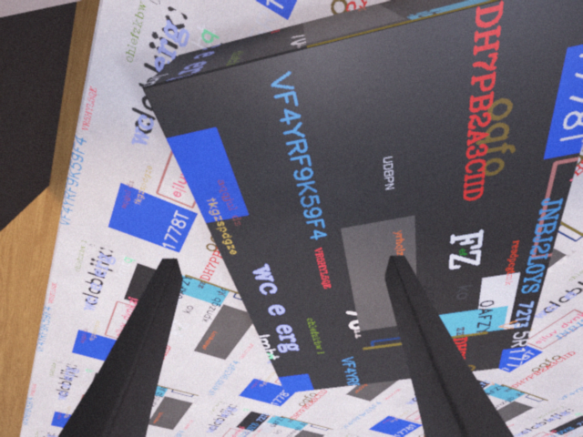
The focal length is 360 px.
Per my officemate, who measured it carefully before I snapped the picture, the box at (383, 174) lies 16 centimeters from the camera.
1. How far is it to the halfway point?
8 centimeters
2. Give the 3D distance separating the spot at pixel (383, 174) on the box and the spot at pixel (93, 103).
16.3 centimeters
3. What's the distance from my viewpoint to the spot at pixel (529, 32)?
12.6 centimeters
